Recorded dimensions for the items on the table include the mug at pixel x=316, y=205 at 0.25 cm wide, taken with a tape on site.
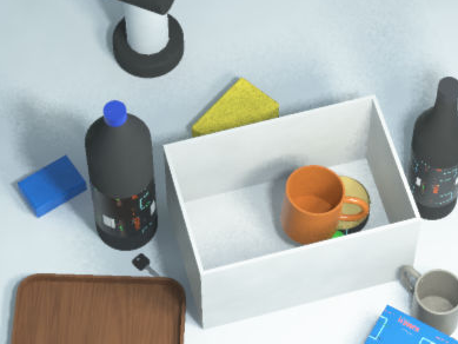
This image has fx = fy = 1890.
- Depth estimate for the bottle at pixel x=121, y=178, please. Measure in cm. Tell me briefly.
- About 247 cm.
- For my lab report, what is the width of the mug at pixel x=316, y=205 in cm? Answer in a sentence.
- About 10 cm, going by the photo. Is 0.25 cm a typo?
